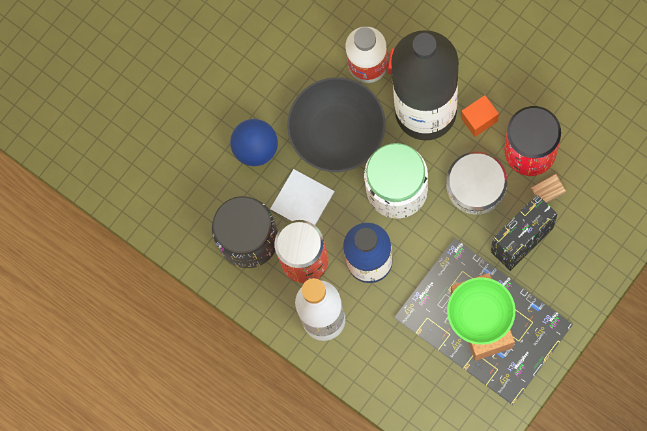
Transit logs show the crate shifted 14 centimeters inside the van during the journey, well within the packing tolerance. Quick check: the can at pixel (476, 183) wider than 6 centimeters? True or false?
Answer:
true
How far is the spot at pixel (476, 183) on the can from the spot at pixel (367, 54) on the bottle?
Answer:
roughly 23 centimeters
